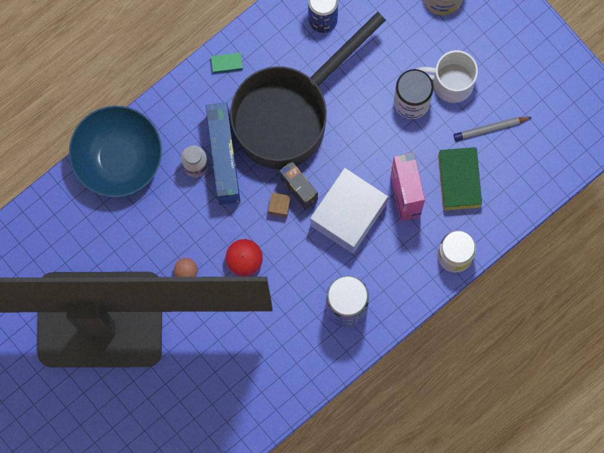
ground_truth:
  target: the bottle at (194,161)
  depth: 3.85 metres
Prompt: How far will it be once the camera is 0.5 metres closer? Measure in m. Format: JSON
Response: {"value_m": 3.35}

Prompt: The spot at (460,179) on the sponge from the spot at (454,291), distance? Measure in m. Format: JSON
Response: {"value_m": 0.2}

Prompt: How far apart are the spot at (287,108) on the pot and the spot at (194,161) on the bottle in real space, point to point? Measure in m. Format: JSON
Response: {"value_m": 0.22}

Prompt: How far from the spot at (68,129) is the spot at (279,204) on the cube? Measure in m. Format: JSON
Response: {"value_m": 1.13}

